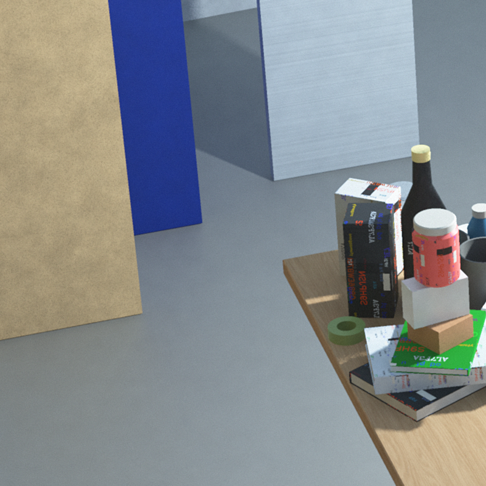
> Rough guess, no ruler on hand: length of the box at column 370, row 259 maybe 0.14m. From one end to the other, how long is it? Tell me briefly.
Estimated 0.19m.
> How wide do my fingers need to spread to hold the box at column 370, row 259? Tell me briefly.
About 0.08m across.
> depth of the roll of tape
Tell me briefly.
It's about 4.43m away.
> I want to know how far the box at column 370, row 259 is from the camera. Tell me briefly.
About 4.41m from the camera.
